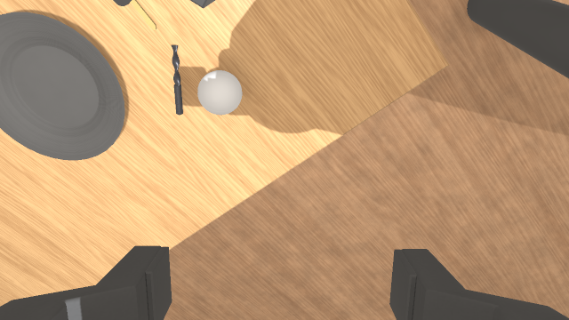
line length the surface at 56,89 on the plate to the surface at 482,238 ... 1252 millimetres
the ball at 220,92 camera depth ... 358 millimetres
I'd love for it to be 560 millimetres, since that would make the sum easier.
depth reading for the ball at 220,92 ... 358 millimetres
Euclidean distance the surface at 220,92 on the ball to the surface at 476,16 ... 735 millimetres
